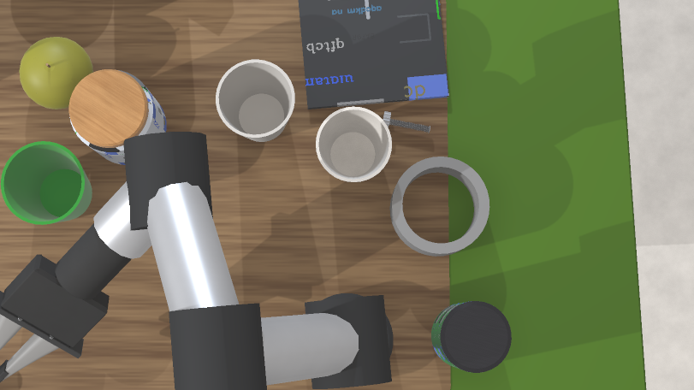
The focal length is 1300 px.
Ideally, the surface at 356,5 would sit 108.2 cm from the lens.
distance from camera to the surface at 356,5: 134.8 cm
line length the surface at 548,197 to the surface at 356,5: 28 cm
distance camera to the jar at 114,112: 121.8 cm
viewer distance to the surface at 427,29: 134.6 cm
